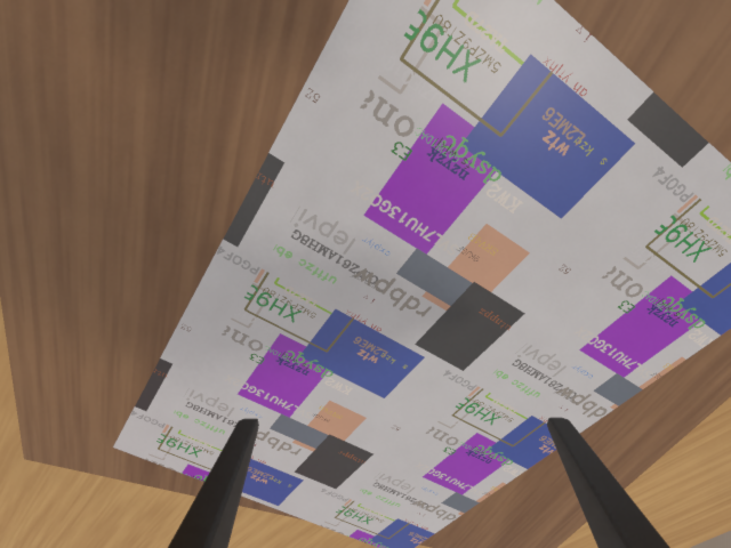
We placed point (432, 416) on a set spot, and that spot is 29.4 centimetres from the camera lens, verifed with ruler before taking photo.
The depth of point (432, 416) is 29.4 centimetres.
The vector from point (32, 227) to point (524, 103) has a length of 26.7 centimetres.
